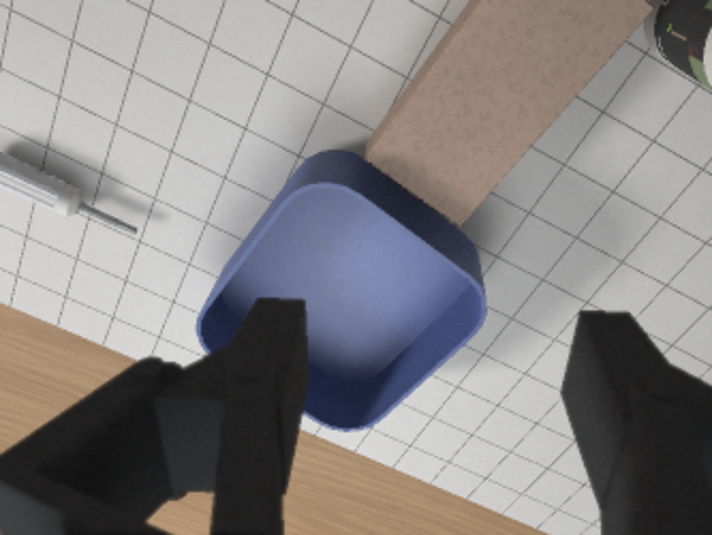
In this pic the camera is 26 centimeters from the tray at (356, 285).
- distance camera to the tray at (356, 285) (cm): 26
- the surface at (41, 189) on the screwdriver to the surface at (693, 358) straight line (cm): 27.4
